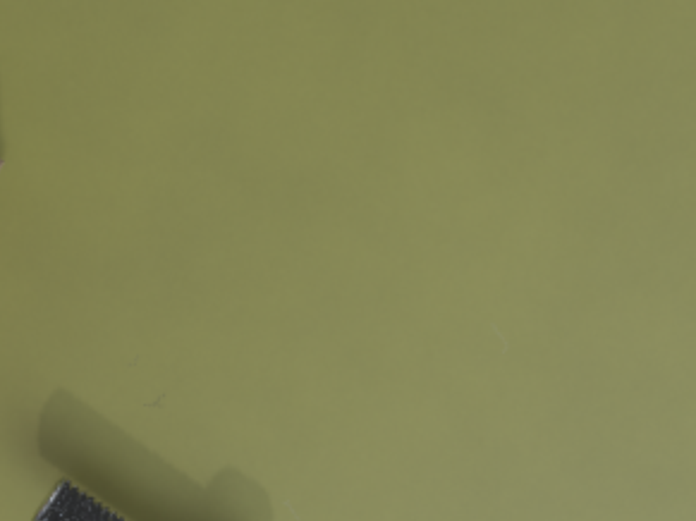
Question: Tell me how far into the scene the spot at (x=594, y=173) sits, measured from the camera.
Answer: about 26 cm

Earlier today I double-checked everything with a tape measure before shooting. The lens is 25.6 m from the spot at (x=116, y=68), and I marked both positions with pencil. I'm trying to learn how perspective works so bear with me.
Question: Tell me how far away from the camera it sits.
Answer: That 25.6 m doesn't fit this picture. I'd estimate 25.6 cm.

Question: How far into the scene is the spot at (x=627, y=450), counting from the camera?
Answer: about 27.1 cm

